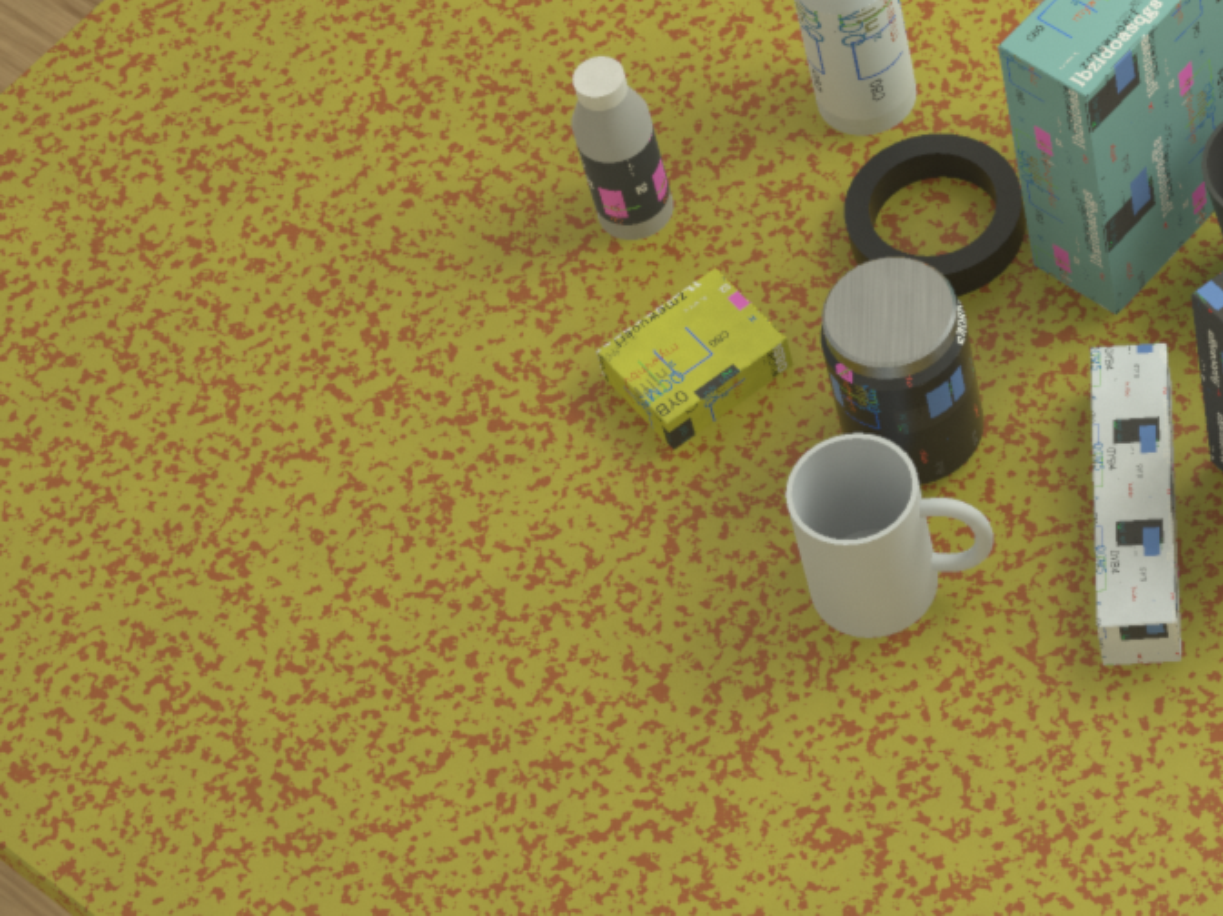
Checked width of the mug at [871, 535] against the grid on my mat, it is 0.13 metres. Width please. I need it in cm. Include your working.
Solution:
True size: about 13.0 cm (given)
So the width is 13.0 cm.
